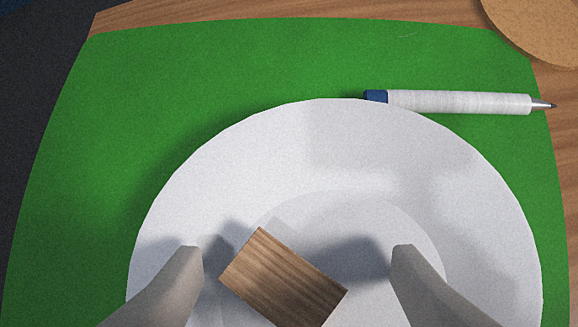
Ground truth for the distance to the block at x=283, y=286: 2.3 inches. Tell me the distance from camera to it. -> It's 2.3 inches away.
